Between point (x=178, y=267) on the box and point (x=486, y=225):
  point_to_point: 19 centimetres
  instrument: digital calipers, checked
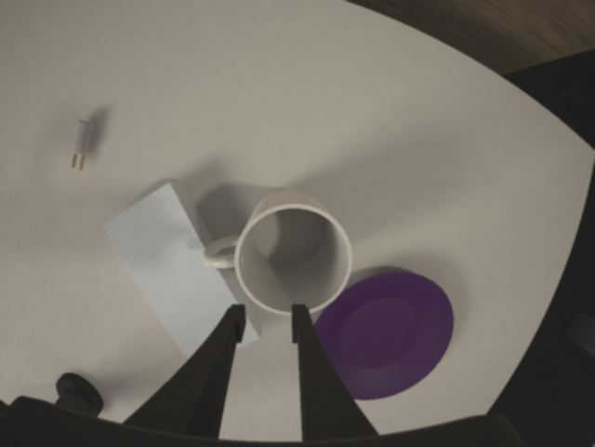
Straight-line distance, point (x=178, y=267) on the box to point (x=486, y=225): 19 centimetres.
